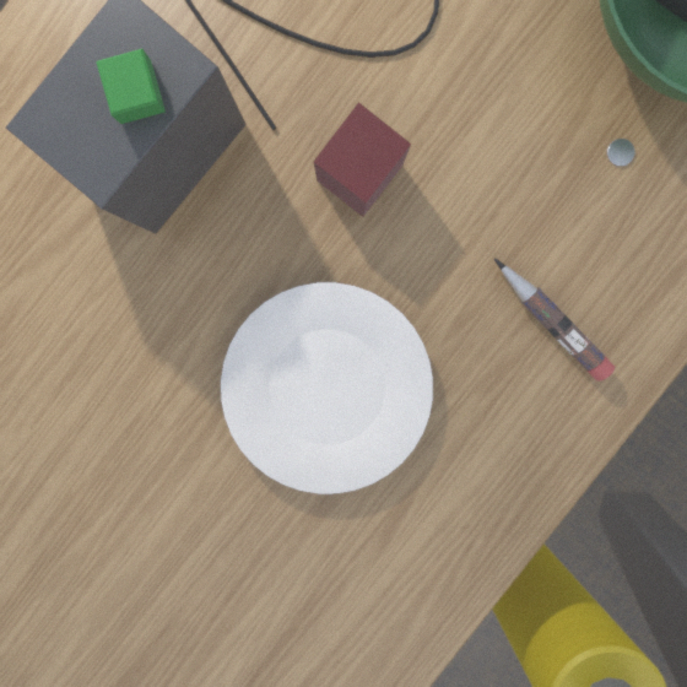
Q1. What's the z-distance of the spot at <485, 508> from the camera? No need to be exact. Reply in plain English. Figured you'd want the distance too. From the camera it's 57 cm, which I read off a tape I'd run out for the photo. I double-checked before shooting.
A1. In camera coordinates, the spot at <485, 508> has a depth of 57 cm.

